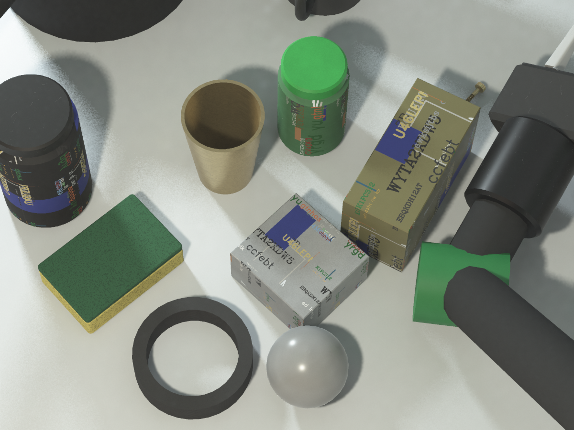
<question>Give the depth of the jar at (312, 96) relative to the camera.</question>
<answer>Approximately 1.36 m.</answer>
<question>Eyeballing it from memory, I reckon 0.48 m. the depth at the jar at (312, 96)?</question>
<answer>Maybe 1.36 m.</answer>
